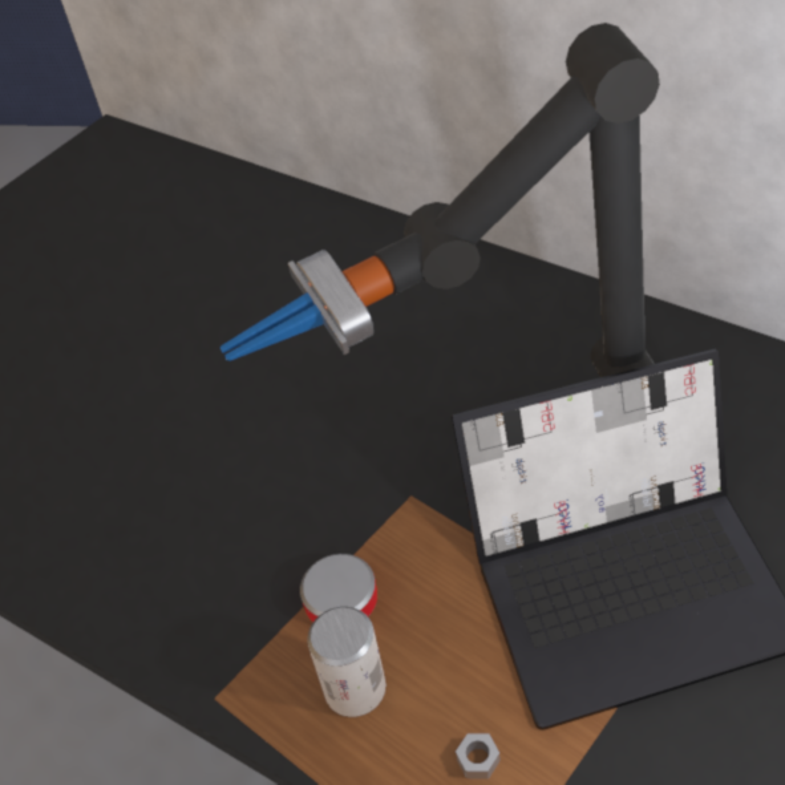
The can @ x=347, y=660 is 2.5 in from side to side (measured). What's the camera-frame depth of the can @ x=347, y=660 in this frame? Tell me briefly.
The can @ x=347, y=660 sits 40 in from the camera.
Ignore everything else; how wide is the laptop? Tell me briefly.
Edge to edge, the laptop spans 12.6 in.
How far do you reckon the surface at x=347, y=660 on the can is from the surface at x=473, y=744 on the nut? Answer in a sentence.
The segment joining the surface at x=347, y=660 on the can and the surface at x=473, y=744 on the nut has a length of 6.6 in.
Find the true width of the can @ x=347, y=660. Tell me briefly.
The width of the can @ x=347, y=660 is 2.5 in.
